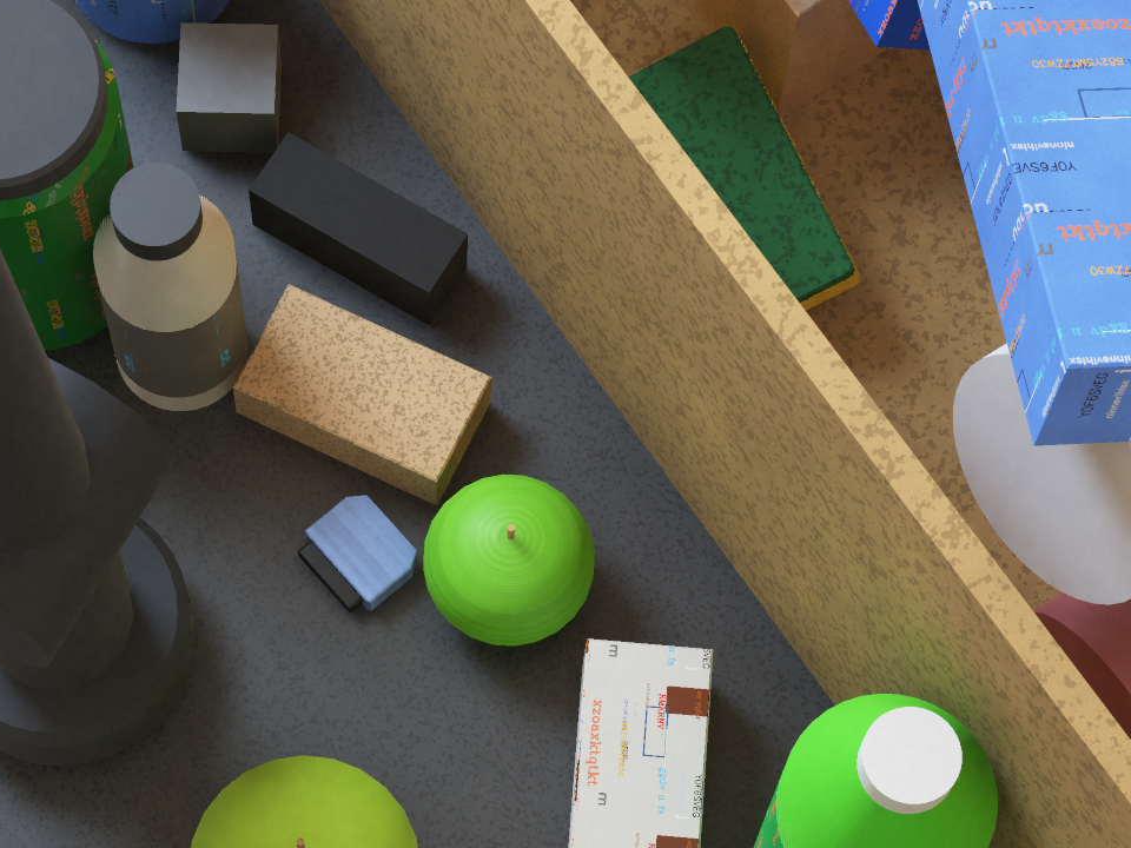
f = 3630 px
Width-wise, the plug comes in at 0.04 meters.
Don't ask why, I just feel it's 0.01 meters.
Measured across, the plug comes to 0.04 meters.
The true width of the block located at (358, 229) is 0.04 meters.
